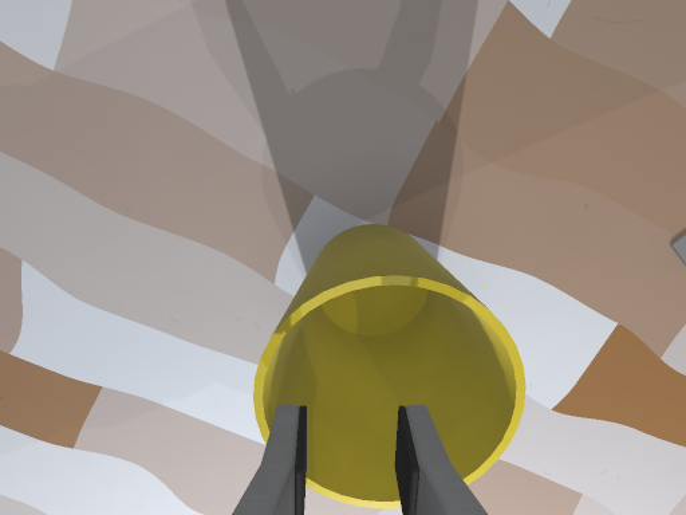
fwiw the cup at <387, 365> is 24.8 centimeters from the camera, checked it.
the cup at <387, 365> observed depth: 24.8 centimeters.
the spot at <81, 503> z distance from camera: 31 centimeters.
